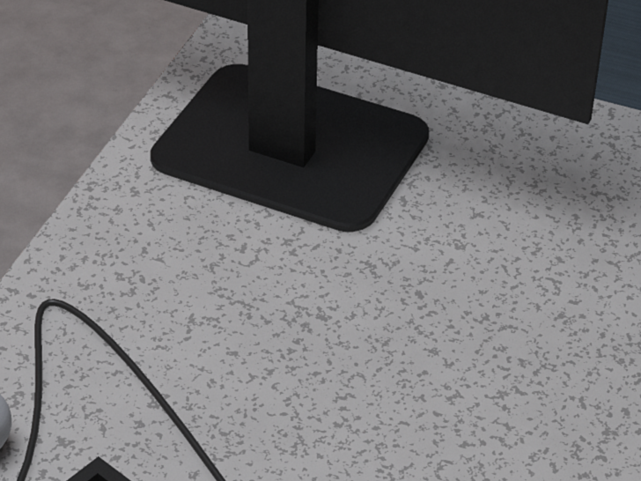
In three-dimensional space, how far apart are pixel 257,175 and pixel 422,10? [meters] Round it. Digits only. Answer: 0.2
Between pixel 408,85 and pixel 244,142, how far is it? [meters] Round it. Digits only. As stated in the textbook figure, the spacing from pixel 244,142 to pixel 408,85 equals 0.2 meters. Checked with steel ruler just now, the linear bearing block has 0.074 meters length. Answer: 0.2
